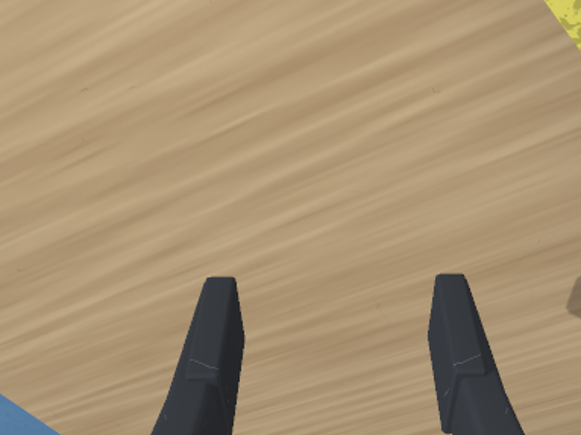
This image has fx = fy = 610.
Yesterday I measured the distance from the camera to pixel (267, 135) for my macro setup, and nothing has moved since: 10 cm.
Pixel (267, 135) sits 10 cm from the camera.
